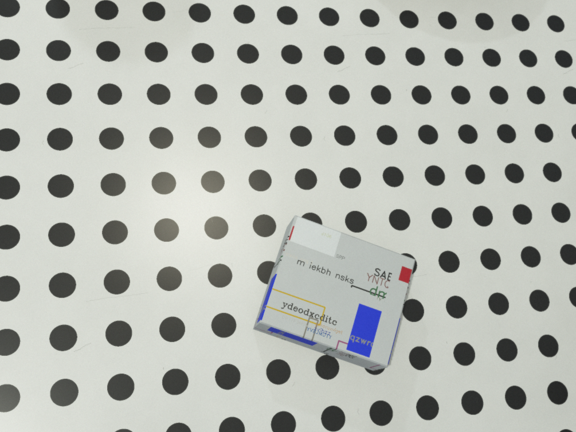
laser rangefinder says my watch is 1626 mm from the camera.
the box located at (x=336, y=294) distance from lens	423 mm
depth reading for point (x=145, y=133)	460 mm
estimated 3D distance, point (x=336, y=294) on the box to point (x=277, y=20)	211 mm
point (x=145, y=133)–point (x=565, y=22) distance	351 mm
